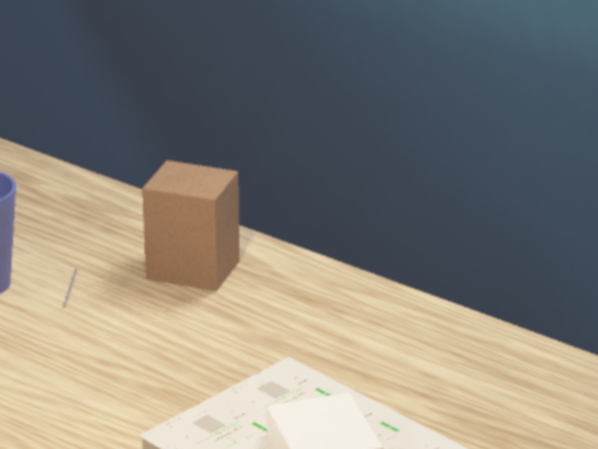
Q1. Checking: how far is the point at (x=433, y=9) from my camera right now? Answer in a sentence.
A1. The depth at the point at (x=433, y=9) is 8.3 ft.

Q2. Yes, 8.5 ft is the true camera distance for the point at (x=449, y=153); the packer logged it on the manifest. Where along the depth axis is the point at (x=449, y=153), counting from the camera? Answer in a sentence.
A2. The point at (x=449, y=153) has a depth from the camera of 8.5 ft.

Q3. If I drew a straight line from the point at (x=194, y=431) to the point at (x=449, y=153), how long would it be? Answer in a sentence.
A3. Measured in 3D, the distance from the point at (x=194, y=431) to the point at (x=449, y=153) is 2.3 ft.

